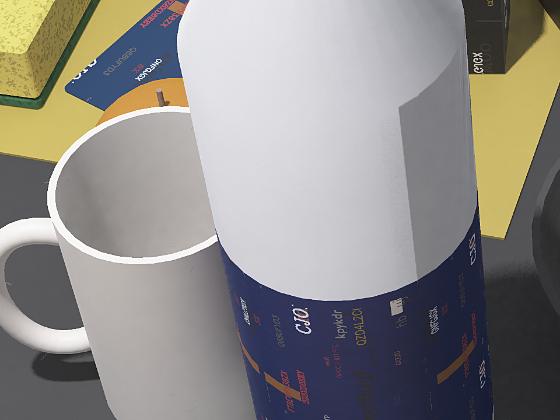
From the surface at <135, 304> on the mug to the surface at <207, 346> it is 0.04 m.
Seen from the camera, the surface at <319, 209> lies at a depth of 0.6 m.
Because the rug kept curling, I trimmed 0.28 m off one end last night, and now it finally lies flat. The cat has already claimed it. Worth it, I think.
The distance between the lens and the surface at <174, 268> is 0.71 m.
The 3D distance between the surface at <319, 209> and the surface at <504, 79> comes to 0.33 m.
